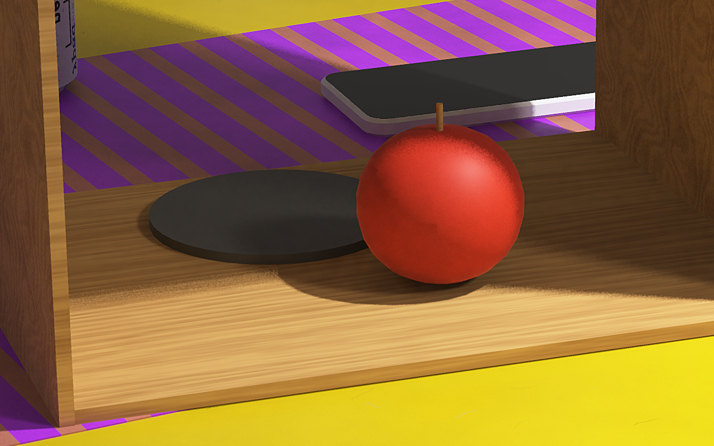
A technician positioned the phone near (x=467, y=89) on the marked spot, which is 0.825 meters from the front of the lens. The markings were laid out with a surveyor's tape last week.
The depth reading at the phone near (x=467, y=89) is 0.825 meters.
